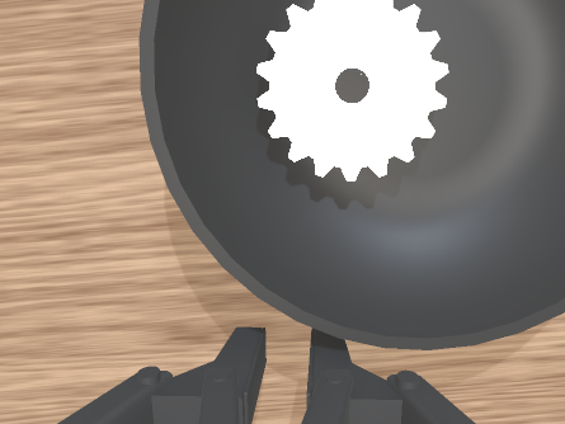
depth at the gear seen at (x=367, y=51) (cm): 11
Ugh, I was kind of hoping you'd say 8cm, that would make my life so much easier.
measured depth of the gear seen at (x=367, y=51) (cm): 11
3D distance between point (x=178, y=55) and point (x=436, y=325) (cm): 8
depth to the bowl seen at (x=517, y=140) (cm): 12
